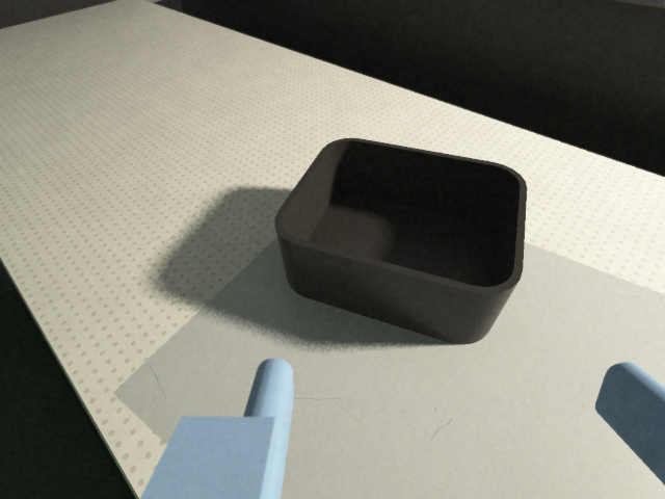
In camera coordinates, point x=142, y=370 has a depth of 32 cm.
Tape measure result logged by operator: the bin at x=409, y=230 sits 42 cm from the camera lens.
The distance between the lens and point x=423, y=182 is 42 cm.
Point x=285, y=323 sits 35 cm from the camera.
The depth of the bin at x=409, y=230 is 42 cm.
